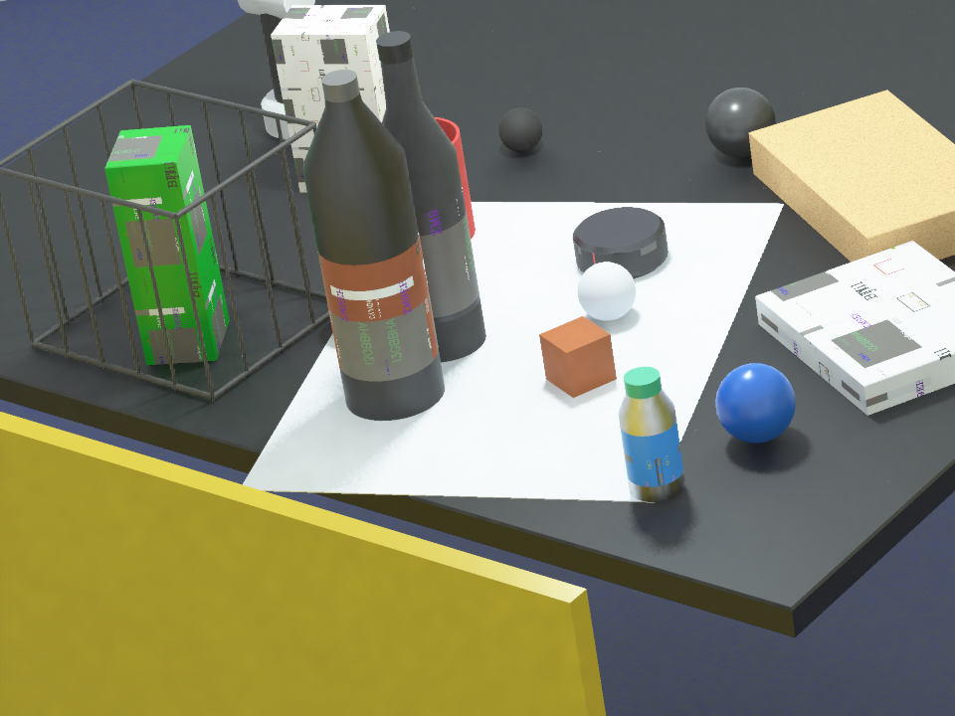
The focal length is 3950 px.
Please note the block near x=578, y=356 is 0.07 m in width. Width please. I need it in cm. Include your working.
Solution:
Real span: about 7.0 cm (given)
So the width is 7.0 cm.
